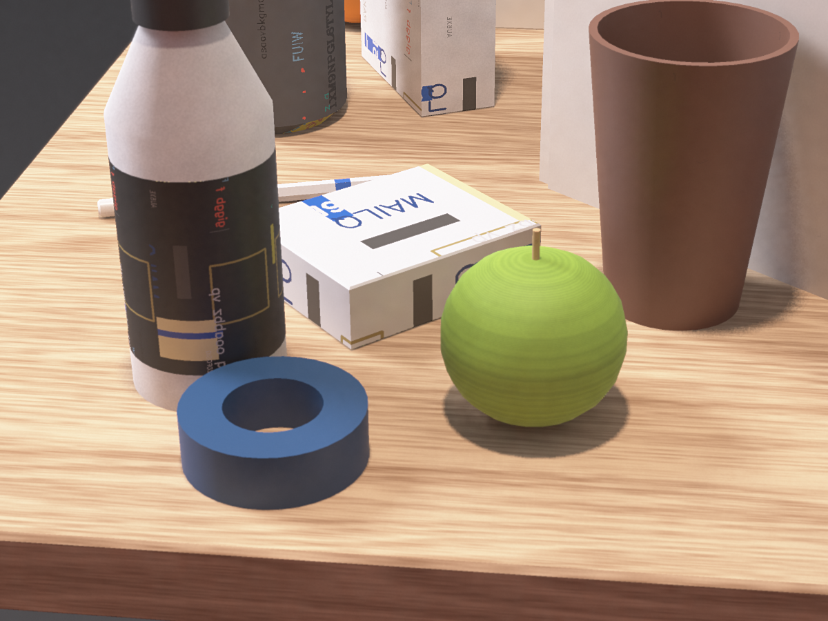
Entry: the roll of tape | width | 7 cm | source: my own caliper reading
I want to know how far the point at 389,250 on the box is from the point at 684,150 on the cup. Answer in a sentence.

The vector from the point at 389,250 on the box to the point at 684,150 on the cup has a length of 13.7 cm.

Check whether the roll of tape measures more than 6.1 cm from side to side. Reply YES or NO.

YES

